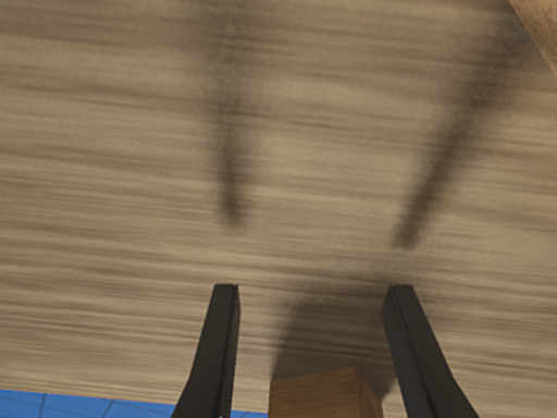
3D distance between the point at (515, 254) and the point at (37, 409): 27 centimeters.
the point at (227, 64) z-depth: 7 centimeters.
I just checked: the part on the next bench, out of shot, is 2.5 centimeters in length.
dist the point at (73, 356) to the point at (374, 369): 14 centimeters.
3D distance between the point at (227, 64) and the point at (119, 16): 2 centimeters.
